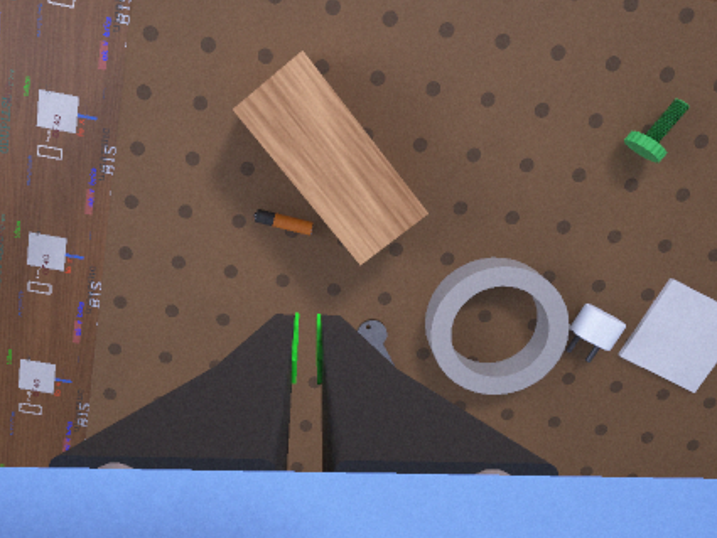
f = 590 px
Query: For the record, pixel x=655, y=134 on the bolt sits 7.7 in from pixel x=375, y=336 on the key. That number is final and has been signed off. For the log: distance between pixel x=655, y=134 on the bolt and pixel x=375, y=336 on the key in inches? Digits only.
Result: 7.7
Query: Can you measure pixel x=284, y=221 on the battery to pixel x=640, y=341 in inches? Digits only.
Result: 9.2
